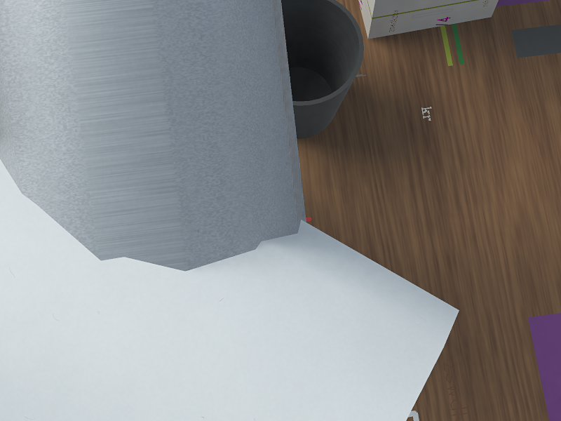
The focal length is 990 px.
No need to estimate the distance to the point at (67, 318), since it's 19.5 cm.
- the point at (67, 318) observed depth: 19.5 cm
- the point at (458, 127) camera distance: 75.4 cm
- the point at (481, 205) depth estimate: 73.5 cm
